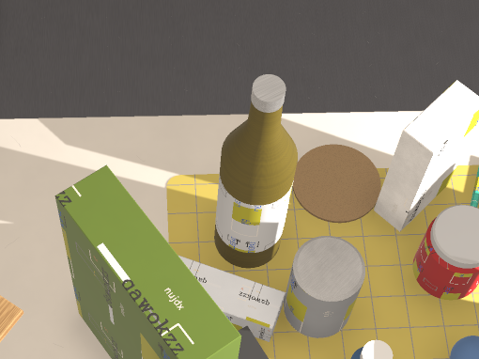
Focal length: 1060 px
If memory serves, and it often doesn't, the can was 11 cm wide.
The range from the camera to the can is 106 cm.
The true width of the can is 7 cm.
